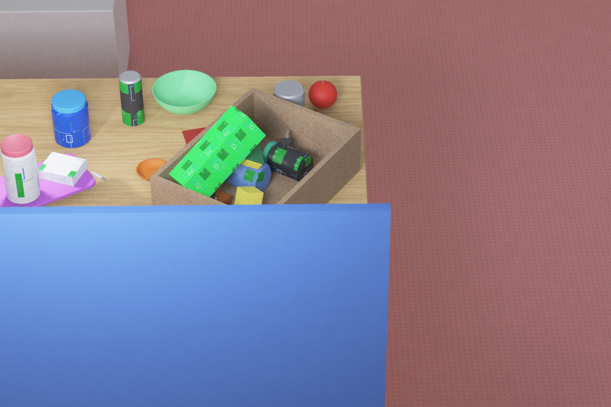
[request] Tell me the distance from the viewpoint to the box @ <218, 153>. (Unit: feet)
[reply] 12.4 feet.
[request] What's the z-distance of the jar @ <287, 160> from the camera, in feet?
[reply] 12.9 feet.
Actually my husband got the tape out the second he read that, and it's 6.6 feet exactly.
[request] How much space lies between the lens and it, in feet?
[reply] 6.6 feet.
